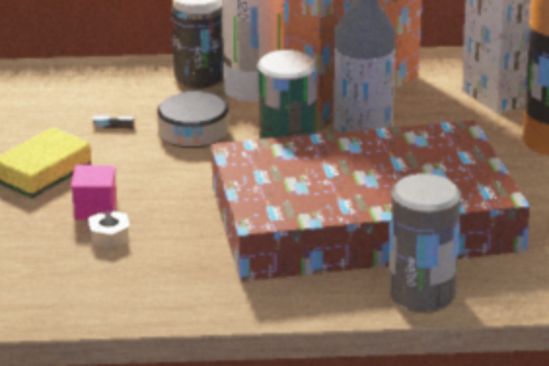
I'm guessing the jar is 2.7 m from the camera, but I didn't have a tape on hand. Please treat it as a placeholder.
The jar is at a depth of 1.99 m.
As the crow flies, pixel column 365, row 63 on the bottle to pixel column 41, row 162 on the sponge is 0.38 m.
